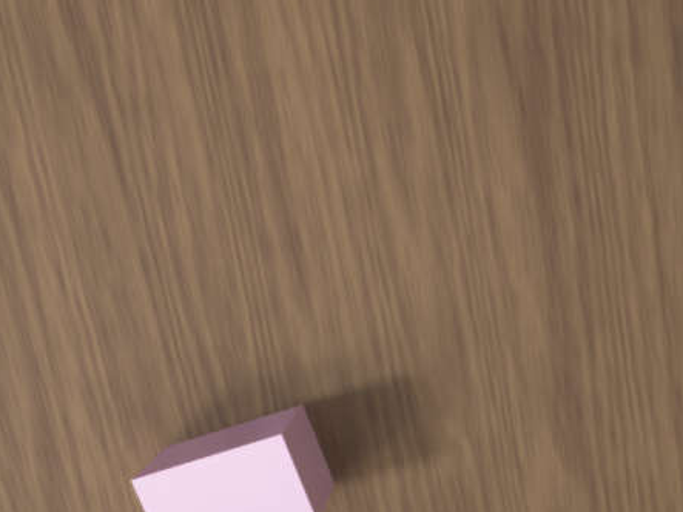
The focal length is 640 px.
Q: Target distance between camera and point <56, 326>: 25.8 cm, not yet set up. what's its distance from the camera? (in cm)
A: Approx. 20.5 cm.
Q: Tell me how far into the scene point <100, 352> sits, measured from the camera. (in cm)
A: Approx. 20.3 cm.
